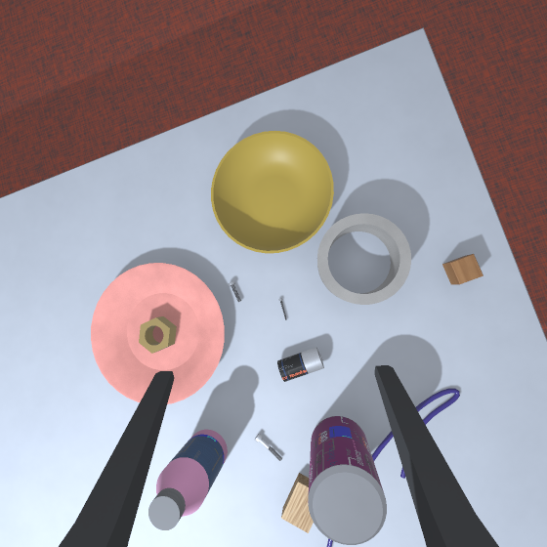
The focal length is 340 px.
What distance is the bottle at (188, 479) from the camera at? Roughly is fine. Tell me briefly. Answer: Around 33cm.
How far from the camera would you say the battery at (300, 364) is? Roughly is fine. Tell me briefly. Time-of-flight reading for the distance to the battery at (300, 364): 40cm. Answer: From what you told me, 40cm.
